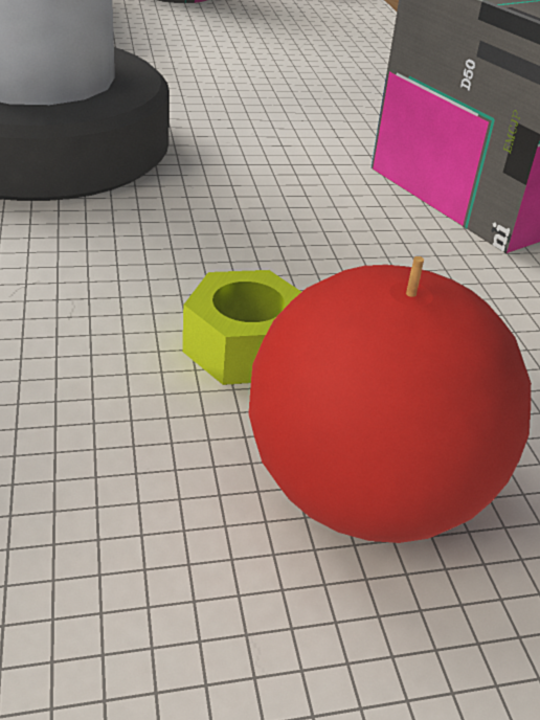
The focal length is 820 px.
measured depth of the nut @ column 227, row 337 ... 264 millimeters.
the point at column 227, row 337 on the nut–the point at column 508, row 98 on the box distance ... 167 millimeters.
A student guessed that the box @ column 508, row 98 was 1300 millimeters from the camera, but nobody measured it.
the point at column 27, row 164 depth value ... 348 millimeters.
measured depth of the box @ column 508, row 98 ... 335 millimeters.
